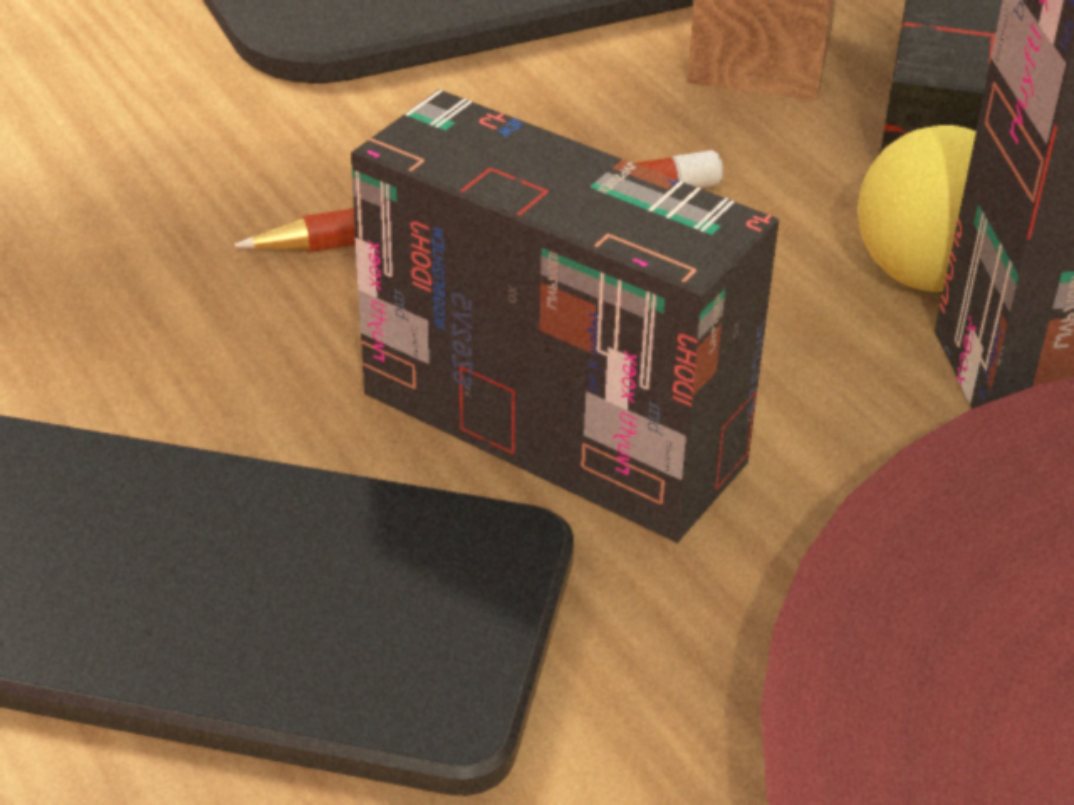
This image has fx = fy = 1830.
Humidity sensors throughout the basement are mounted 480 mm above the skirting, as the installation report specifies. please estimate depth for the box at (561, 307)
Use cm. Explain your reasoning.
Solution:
Actual size ≈ 9.0 cm
Opposite edges: (356, 238), (755, 391)
Size in the image = sqrt((755 - 356)^2 + (391 - 238)^2) = 427 px
Depth = focal length * actual size / size in the image = 1830 * 9.0 / 427 = 38.6 cm
